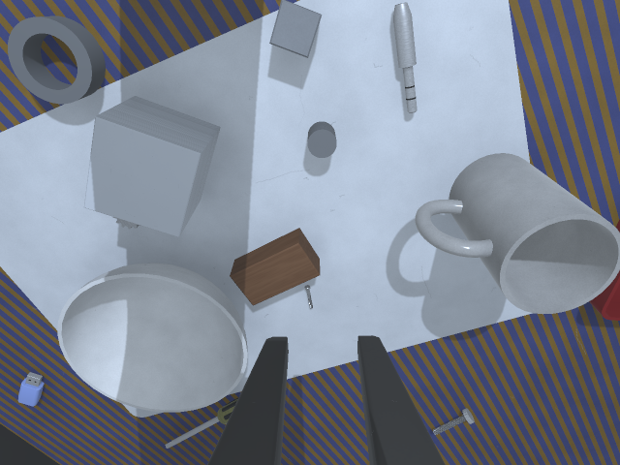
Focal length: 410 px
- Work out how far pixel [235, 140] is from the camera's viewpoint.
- ~29.4 centimeters
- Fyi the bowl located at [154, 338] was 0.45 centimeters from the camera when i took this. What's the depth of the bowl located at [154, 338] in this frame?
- Roughly 37.7 centimeters. The 0.45 centimeters figure must have the wrong number or unit.
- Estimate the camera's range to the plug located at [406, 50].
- ~25.5 centimeters
